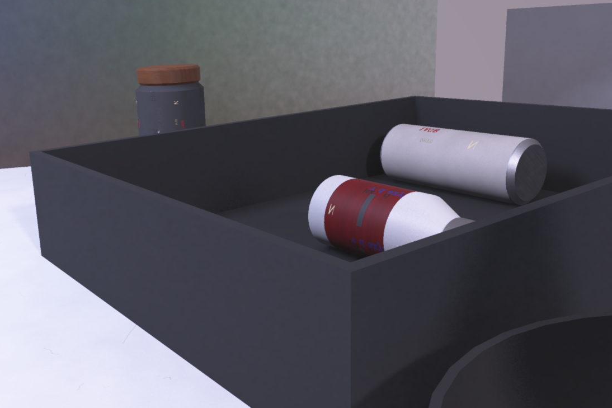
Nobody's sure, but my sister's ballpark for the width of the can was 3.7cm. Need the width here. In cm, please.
5.2cm
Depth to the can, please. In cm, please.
52.7cm
